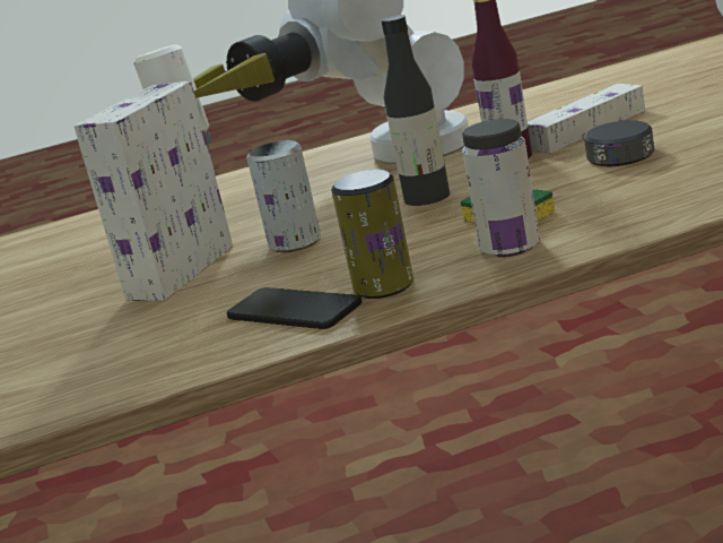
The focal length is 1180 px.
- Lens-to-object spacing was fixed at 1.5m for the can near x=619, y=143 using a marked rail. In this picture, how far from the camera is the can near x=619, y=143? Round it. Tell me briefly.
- It's 1.5m, as stated.
